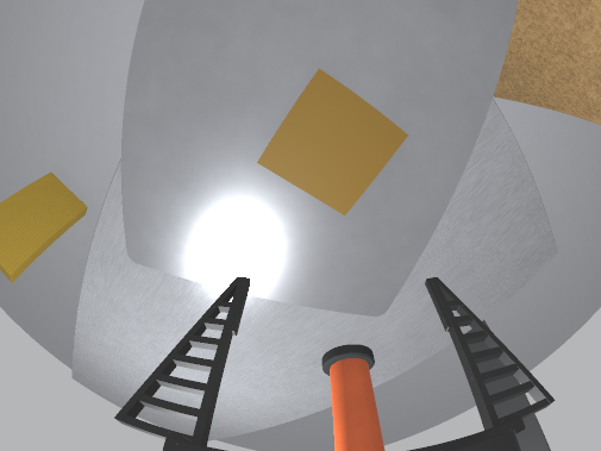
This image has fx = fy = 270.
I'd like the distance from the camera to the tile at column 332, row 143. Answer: 242 mm
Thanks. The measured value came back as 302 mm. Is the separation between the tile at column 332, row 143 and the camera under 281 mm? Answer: No
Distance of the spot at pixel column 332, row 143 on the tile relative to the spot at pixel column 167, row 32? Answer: 249 mm
